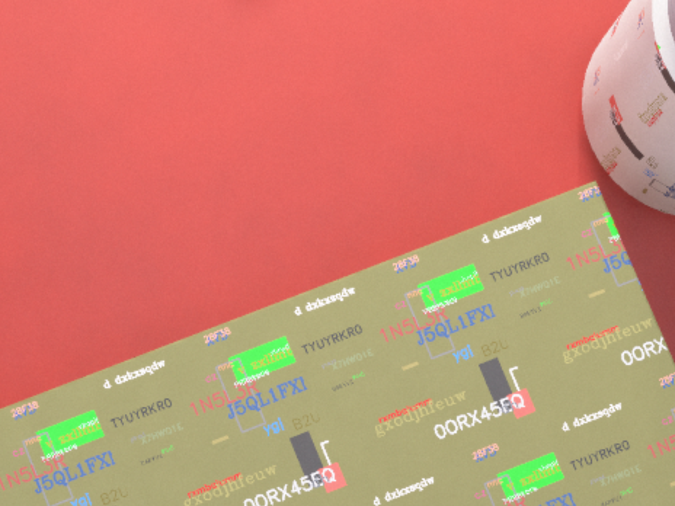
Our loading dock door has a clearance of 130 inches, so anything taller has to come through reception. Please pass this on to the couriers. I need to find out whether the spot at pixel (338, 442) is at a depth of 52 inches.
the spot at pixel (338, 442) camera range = 41 inches
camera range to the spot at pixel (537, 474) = 41 inches
